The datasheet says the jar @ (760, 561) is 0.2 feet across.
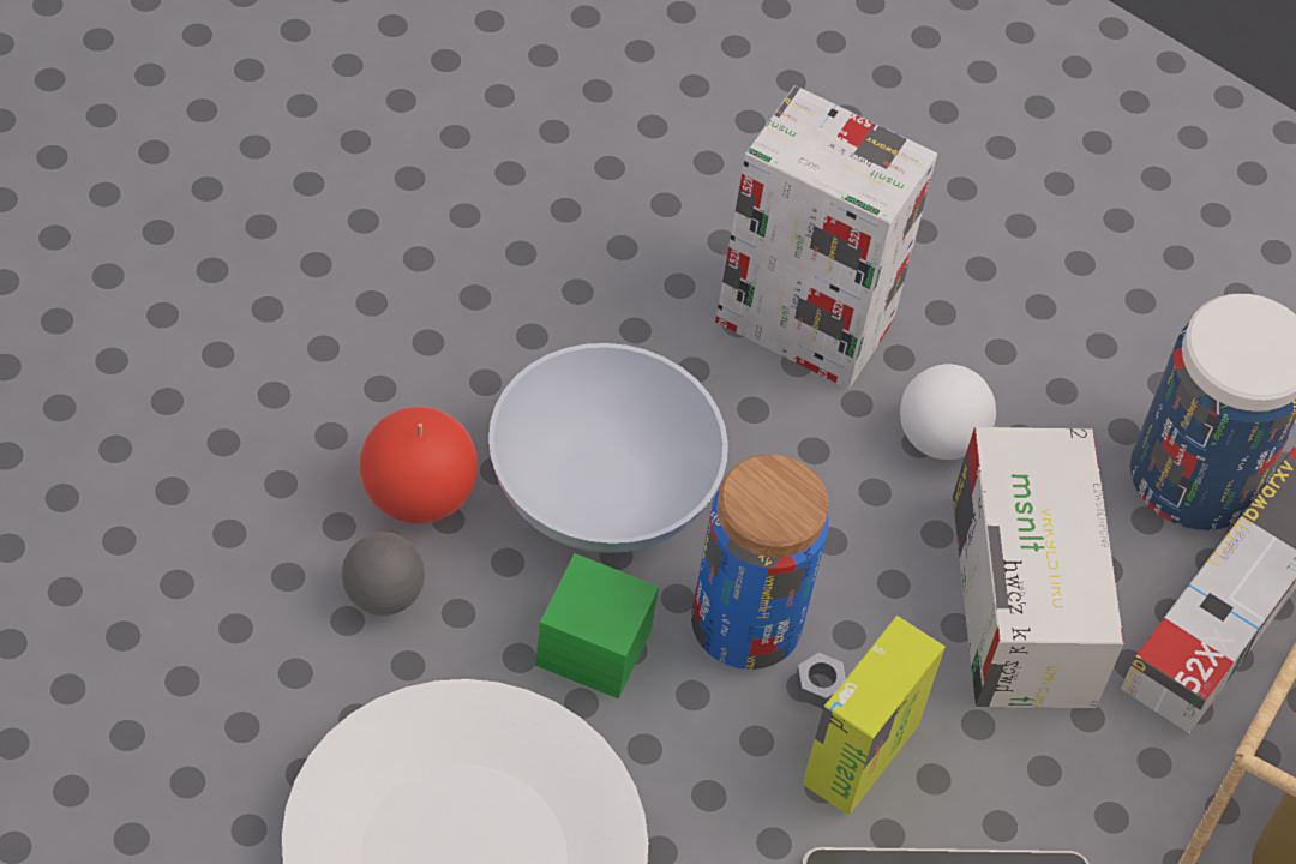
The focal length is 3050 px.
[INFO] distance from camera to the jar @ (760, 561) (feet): 5.2
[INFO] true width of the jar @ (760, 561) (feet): 0.2
